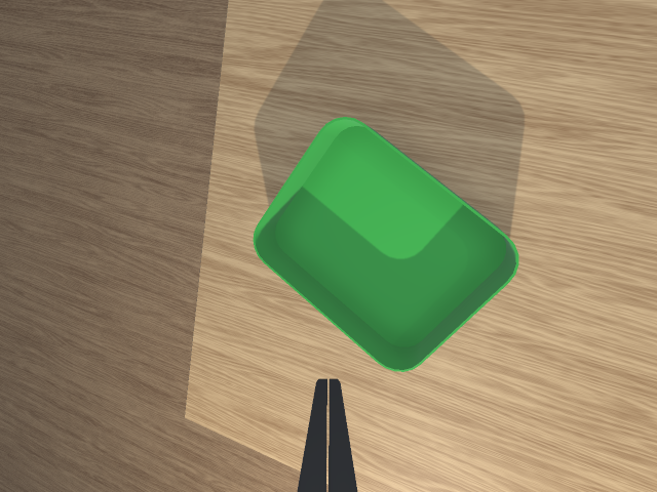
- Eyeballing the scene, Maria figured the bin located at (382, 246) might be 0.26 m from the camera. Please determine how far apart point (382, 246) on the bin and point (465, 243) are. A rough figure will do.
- ~0.11 m
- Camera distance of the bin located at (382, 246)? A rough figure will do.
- ~0.48 m
